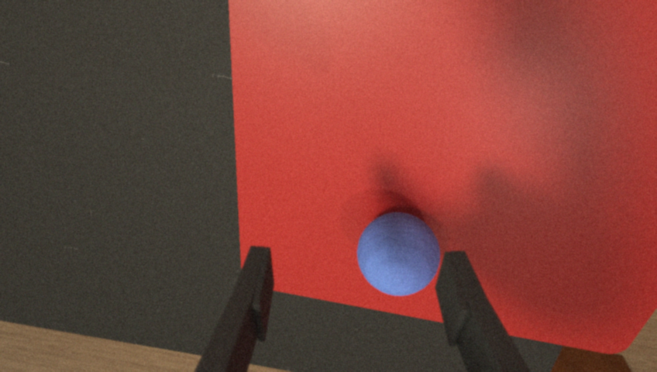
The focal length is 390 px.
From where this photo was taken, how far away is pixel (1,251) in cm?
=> 43.6 cm
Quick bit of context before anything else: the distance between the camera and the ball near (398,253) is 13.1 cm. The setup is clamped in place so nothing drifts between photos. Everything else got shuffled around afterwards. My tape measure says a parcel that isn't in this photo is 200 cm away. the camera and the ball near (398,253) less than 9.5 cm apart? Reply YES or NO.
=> NO
